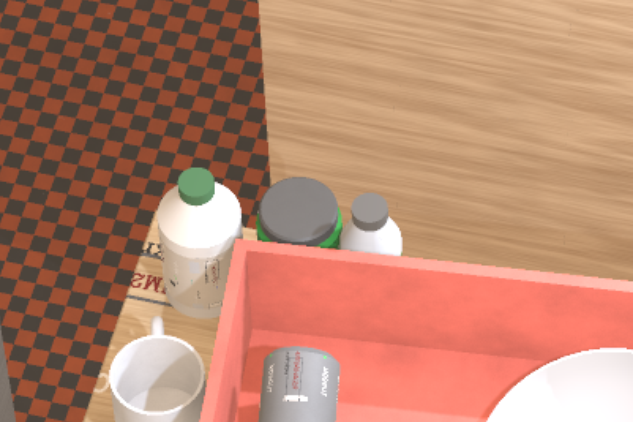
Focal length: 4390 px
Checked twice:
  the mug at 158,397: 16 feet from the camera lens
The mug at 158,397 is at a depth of 16 feet.
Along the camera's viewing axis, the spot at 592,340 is 15.9 feet out.
